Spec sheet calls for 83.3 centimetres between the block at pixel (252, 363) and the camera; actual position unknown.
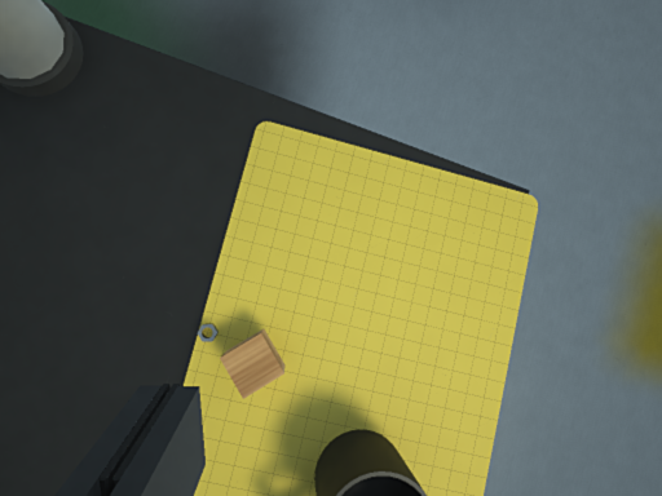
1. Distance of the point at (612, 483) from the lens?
about 123.9 centimetres
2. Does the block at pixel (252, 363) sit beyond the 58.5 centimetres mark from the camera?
no
